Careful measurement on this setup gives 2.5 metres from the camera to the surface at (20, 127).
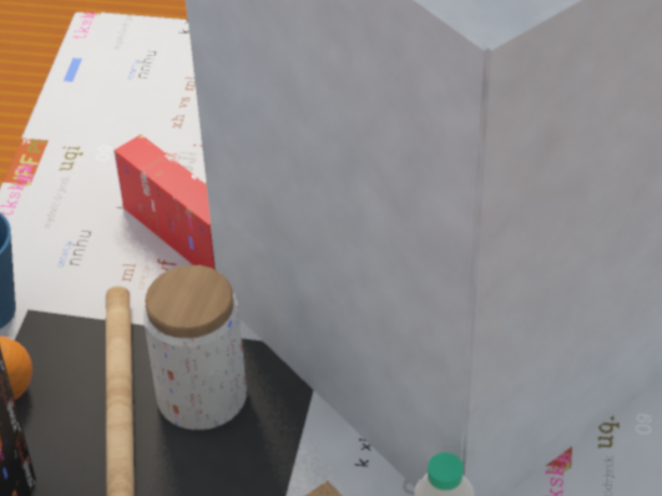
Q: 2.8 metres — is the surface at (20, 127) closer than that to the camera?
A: yes
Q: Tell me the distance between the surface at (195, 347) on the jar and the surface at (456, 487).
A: ~0.2 metres
